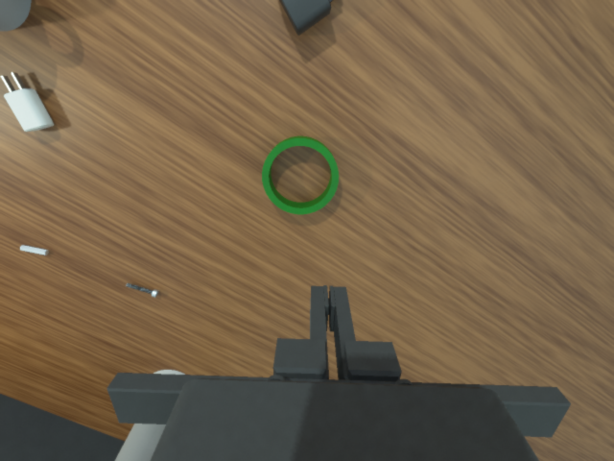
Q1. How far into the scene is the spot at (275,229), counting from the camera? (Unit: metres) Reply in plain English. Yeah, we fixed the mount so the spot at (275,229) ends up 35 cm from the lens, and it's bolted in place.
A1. Measured from the camera, the spot at (275,229) is 0.35 m away.

